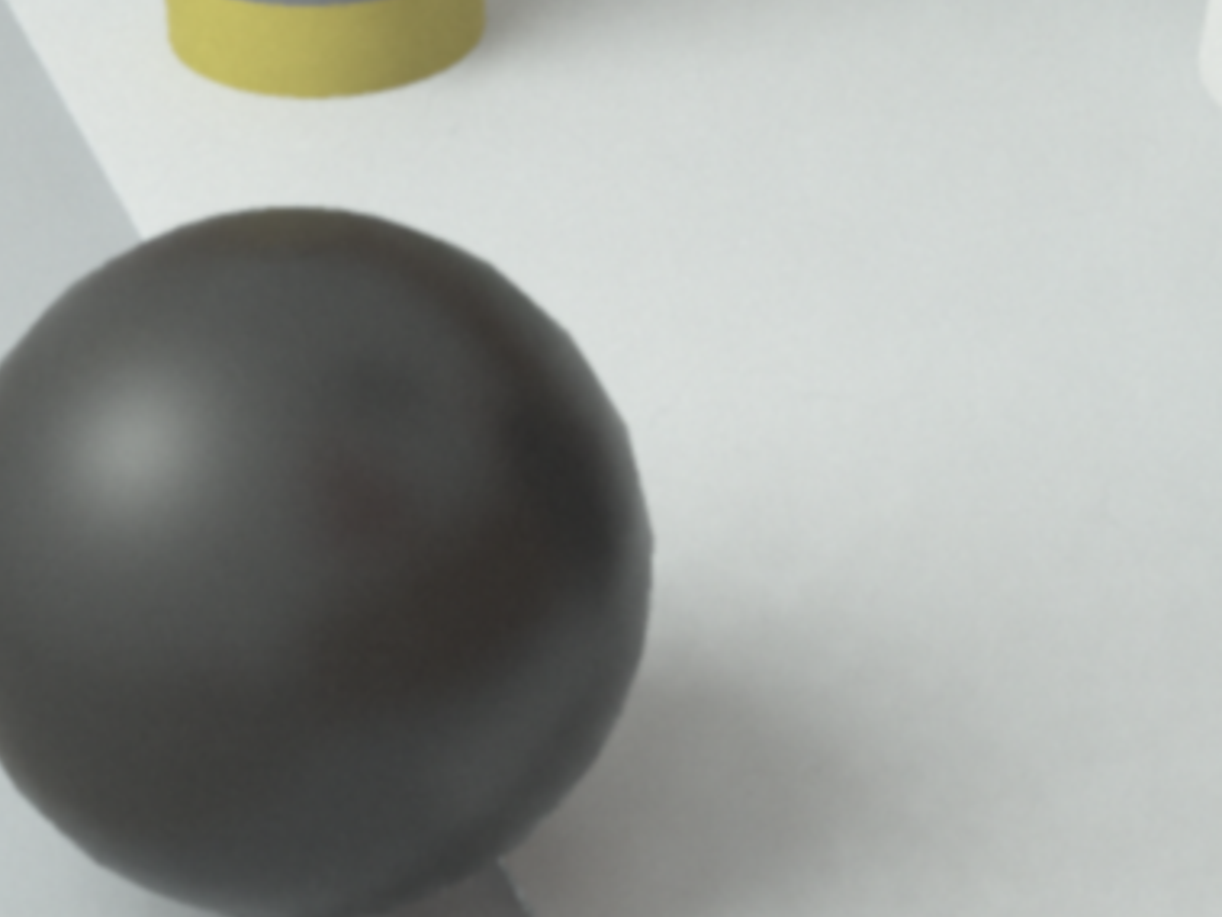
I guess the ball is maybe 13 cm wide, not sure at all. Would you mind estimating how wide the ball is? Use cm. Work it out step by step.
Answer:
Depth ≈ 23.7 cm
Endpoints: (45, 817), (549, 312)
Apparent size = √((549 - 45)² + (817 - 312)²) = 713 px
Focal length ≈ 2650 px
Actual size = depth · apparent size / focal length = 23.7 · 713 / 2650 = 6.4 cm
